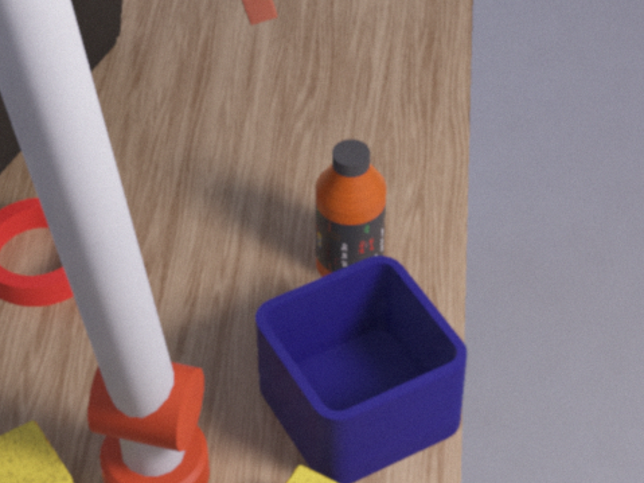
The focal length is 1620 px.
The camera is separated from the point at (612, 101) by 285 centimetres.
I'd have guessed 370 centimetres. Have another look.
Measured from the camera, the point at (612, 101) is 285 centimetres away.
